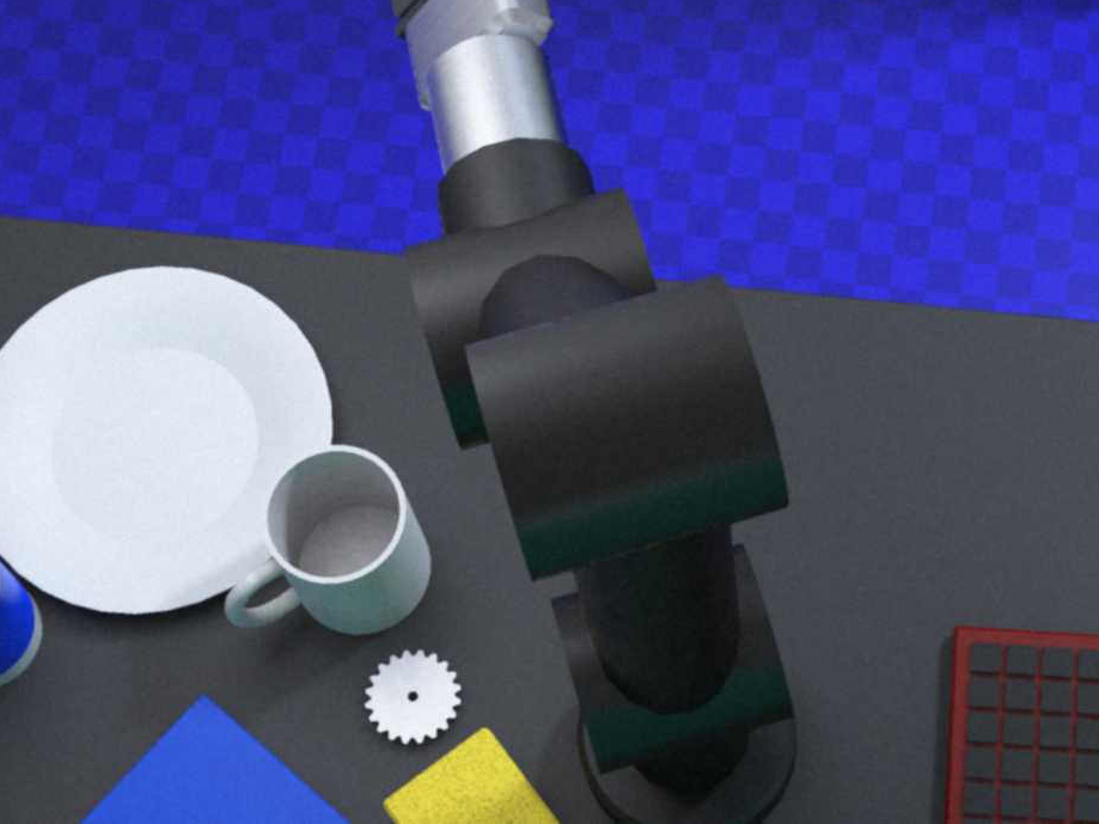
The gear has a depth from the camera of 1.5 m.
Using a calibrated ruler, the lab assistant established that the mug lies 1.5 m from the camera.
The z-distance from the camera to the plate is 1.5 m.
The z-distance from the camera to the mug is 1.5 m.
